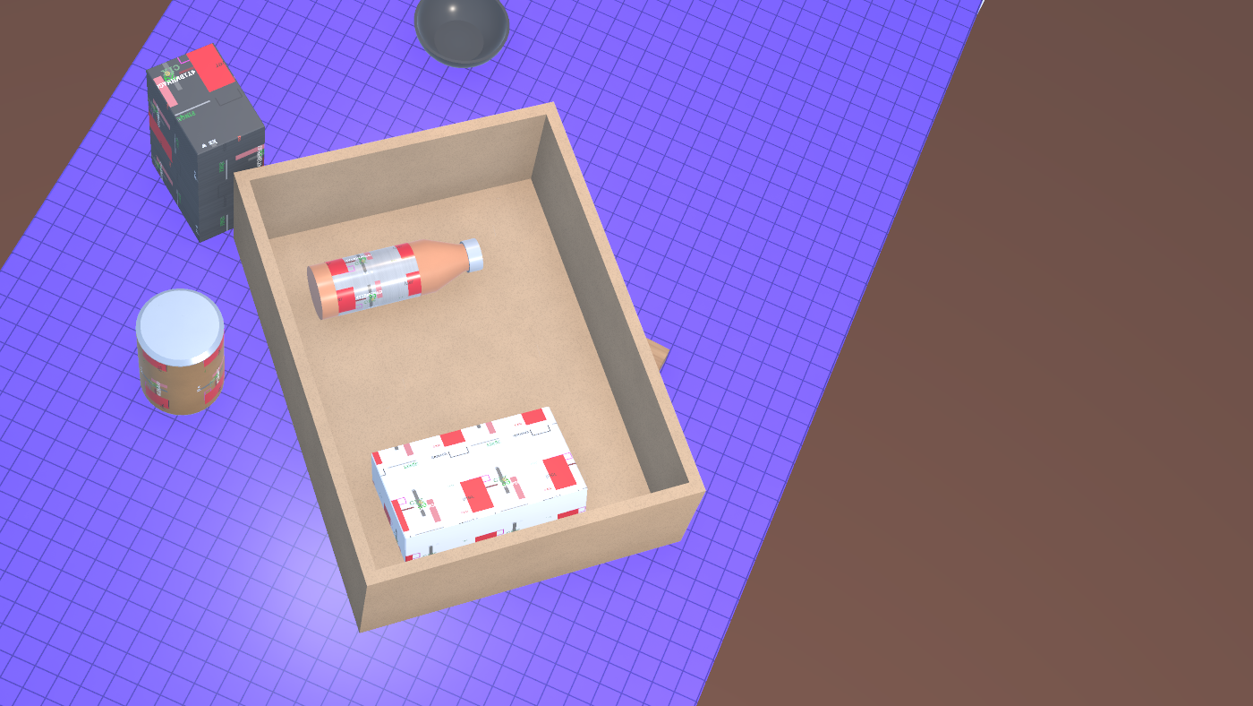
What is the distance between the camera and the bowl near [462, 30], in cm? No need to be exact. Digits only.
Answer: 218
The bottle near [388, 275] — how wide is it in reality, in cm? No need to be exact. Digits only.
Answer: 5
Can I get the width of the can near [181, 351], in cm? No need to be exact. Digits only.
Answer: 7
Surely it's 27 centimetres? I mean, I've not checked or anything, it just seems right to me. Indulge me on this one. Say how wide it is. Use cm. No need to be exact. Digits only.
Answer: 7
